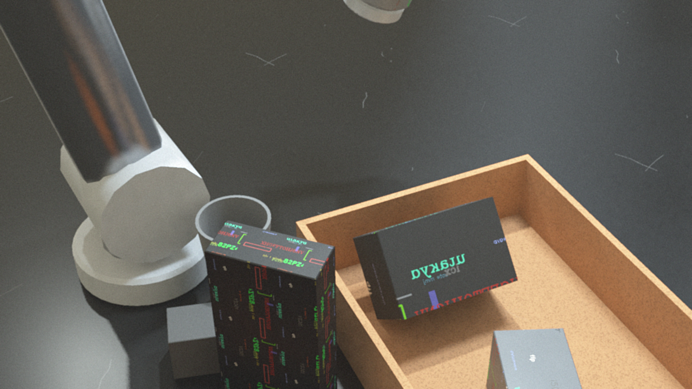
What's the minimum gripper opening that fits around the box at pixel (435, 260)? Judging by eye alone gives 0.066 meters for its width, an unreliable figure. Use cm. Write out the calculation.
Depth ≈ 83.2 cm
Edge pixels: (422, 216), (448, 304)
Span in pixels = sqrt((448 - 422)^2 + (304 - 216)^2) = 92 px
Focal length ≈ 930 px
True span = depth * span in pixels / focal length = 83.2 * 92 / 930 = 8.2 cm
